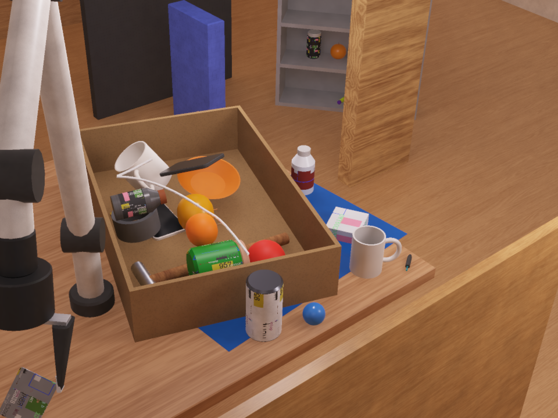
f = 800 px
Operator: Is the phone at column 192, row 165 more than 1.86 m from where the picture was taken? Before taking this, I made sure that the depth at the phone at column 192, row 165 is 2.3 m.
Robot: Yes
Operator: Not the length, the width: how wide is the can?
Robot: 0.09 m
